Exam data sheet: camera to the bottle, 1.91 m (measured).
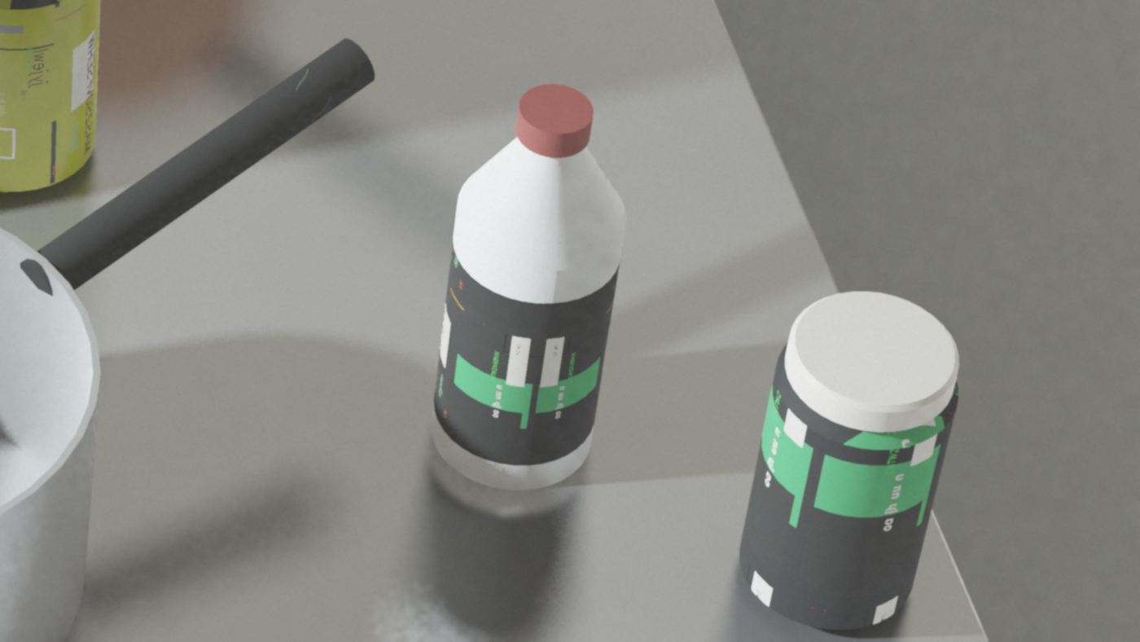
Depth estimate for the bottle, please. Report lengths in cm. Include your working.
Depth ≈ 191.0 cm (your figure)
Answer: 191.0 cm
